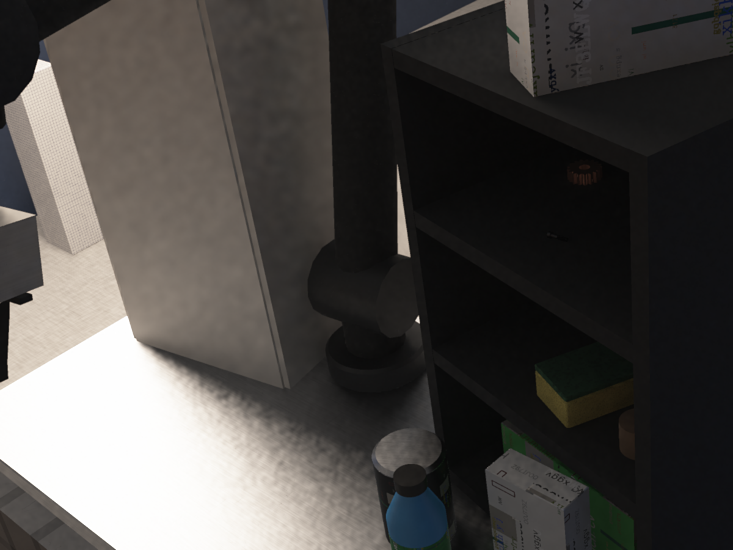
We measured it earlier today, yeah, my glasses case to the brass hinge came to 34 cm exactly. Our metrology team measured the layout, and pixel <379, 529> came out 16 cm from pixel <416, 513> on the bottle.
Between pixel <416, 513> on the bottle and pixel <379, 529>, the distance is 16 cm.
